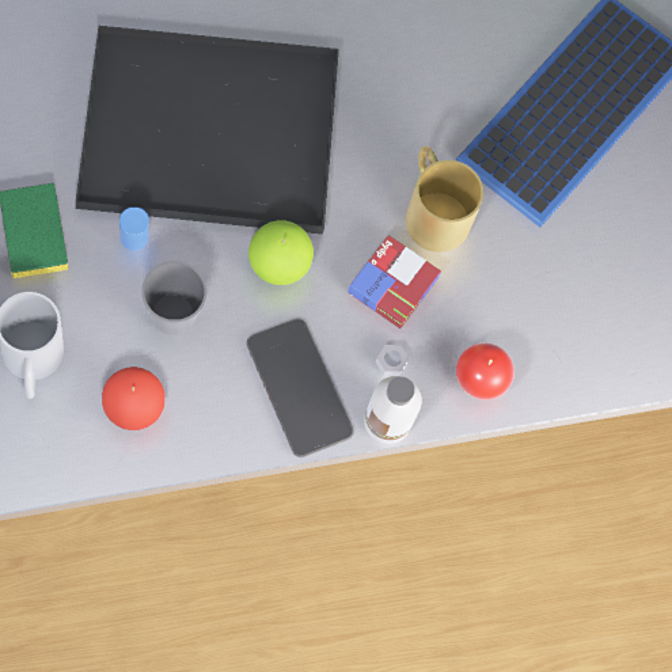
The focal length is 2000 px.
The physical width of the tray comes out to 1 foot.
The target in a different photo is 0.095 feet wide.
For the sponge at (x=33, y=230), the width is 0.2 feet.
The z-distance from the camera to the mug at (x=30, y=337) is 7.7 feet.
